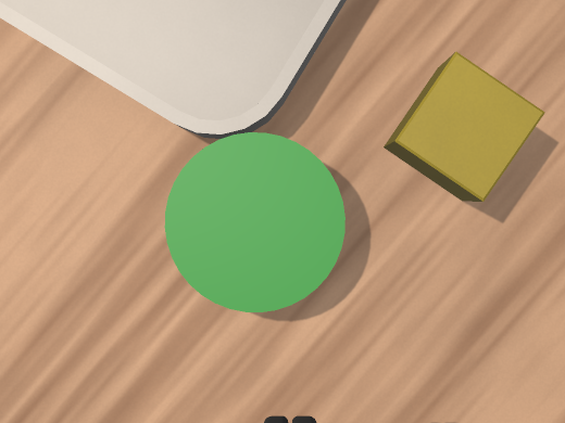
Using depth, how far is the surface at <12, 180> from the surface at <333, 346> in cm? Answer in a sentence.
That's roughly 11.8cm.
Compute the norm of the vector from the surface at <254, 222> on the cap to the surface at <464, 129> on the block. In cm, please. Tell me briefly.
About 6.6cm.
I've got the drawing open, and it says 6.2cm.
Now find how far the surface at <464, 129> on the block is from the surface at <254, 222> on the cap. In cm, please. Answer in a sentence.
I get 6.2cm.
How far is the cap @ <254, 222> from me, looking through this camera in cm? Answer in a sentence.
That's 22cm.
